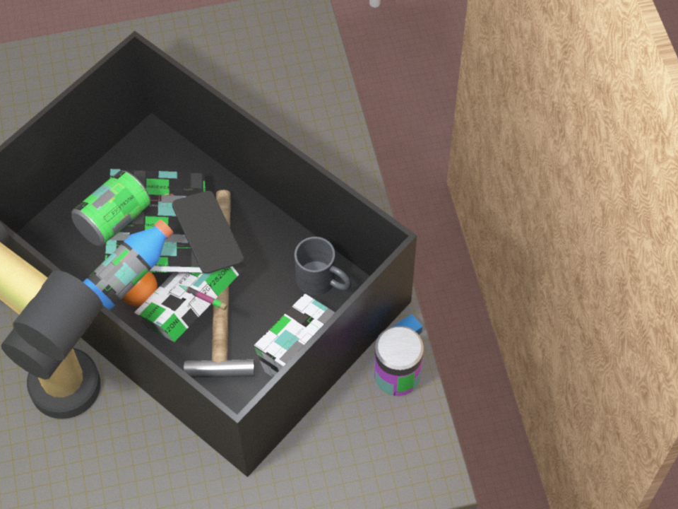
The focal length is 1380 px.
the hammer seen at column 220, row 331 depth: 2.22 metres
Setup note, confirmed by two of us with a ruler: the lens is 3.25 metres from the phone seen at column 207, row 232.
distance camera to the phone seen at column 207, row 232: 3.25 metres
